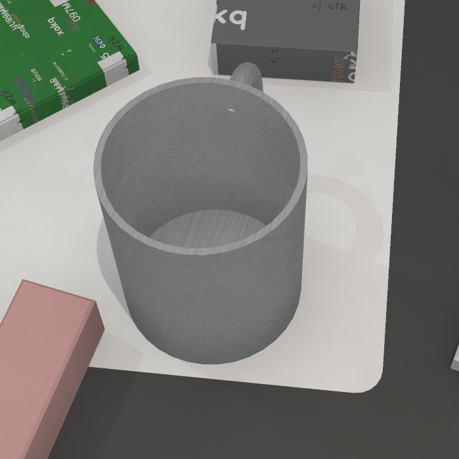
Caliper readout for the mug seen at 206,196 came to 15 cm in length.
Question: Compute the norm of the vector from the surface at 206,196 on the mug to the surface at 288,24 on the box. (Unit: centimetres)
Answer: 12.4 cm

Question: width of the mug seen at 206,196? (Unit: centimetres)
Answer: 9.5 cm

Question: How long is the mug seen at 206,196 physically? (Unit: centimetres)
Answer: 15 cm

